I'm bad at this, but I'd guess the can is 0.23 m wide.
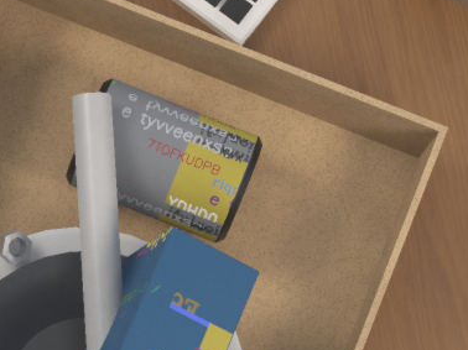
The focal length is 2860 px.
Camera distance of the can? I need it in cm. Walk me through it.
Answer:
Actual span ~ 8.8 cm
Endpoints: (114, 141), (244, 192)
Span in pixels = sqrt((244 - 114)**2 + (192 - 141)**2) = 140 px
Depth = focal length * actual span / span in pixels = 2860 * 8.8 / 140 = 179.8 cm
